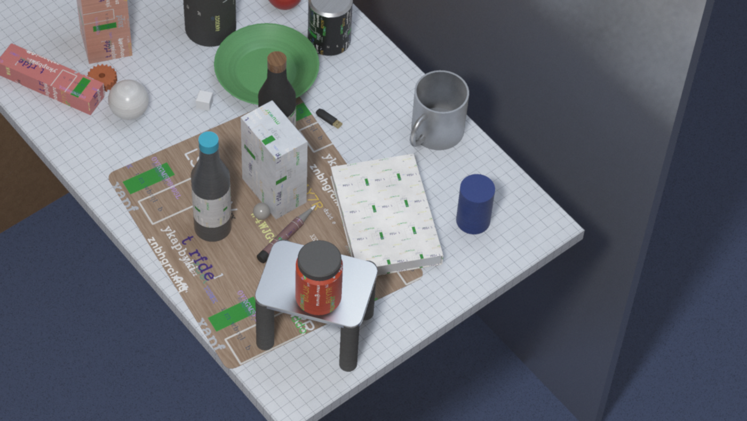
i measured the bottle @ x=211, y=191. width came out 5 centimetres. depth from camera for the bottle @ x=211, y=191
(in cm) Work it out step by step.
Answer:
Physical size = 5.0 cm (as stated)
Endpoints: (191, 187), (230, 185)
Apparent size = sqrt((230 - 191)**2 + (187 - 185)**2) = 39 px
Focal length ~ 2010 px
Depth = focal length * physical size / apparent size = 2010 * 5.0 / 39 = 257.7 cm
